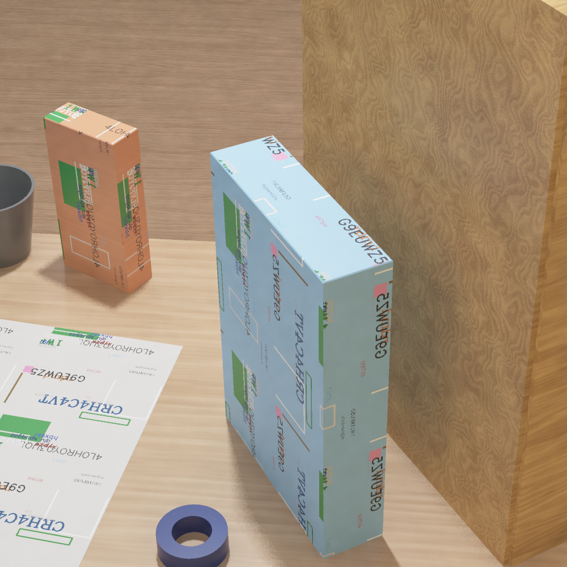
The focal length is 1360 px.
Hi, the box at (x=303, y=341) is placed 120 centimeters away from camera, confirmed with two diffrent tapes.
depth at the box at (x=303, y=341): 120 centimeters.
